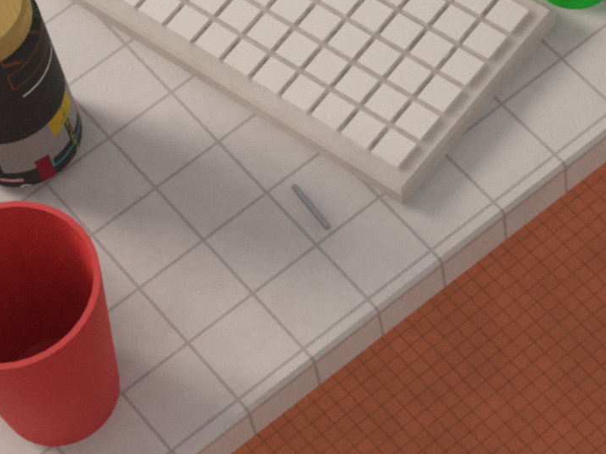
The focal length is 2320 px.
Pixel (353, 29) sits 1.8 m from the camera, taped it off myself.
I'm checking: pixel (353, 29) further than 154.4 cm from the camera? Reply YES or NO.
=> YES
